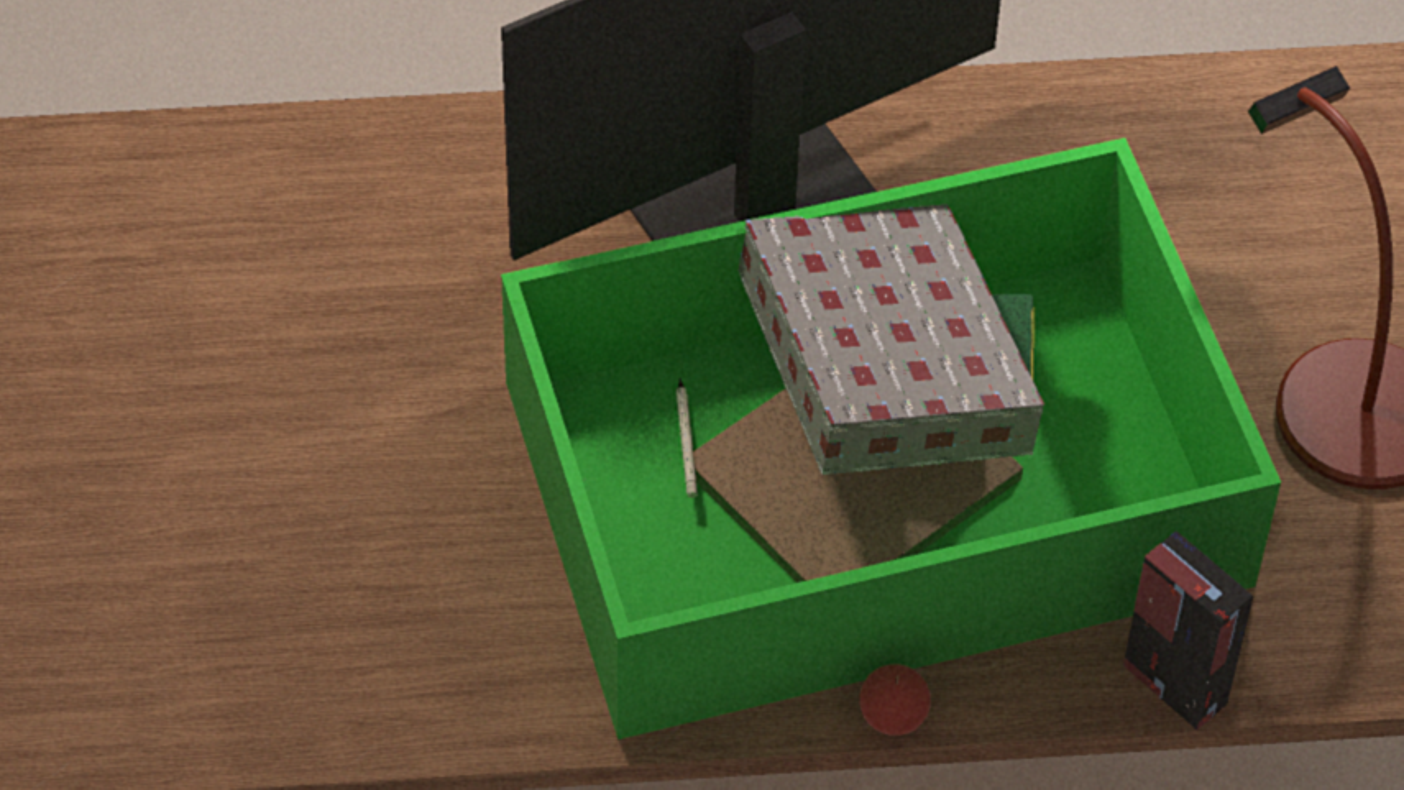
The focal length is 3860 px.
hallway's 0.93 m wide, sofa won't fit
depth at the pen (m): 3.56
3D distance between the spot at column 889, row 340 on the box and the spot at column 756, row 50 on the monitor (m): 0.3
